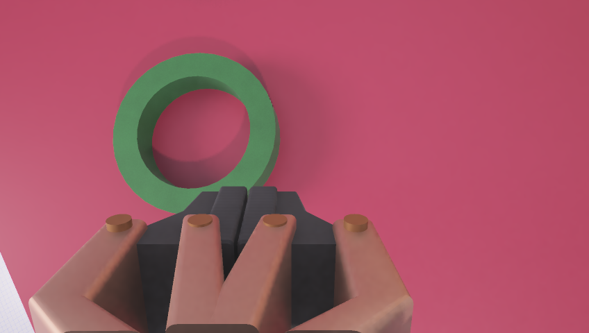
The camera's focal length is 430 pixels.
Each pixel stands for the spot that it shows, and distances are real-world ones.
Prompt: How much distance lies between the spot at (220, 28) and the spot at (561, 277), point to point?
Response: About 28.5 centimeters apart.

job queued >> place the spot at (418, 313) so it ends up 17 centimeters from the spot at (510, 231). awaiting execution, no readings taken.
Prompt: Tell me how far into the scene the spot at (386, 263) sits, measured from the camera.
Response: It's 6.9 centimeters away.

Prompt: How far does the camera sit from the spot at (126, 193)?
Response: The spot at (126, 193) sits about 30.5 centimeters away.

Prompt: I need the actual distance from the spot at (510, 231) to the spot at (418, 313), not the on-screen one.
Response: Approximately 7.9 centimeters.

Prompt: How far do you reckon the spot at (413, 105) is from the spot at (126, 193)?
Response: I get 20.9 centimeters.

